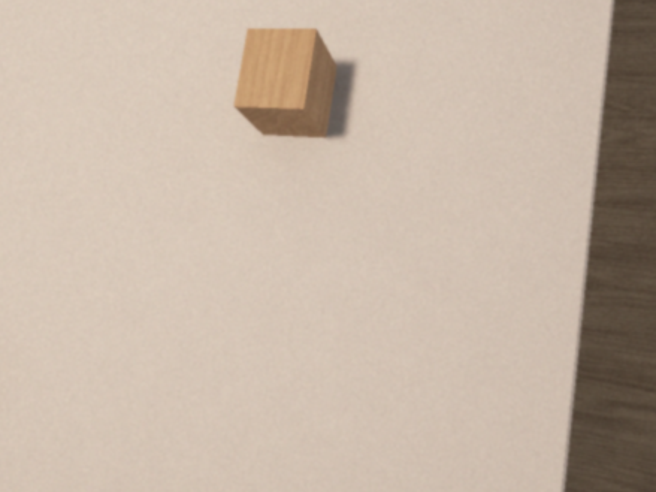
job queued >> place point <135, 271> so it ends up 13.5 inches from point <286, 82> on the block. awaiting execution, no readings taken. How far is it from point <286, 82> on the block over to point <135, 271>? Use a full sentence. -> A string stretched from point <286, 82> on the block to point <135, 271> would measure 7.2 inches.
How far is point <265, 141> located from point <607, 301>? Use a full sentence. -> A straight line from point <265, 141> to point <607, 301> would be 31.5 inches long.
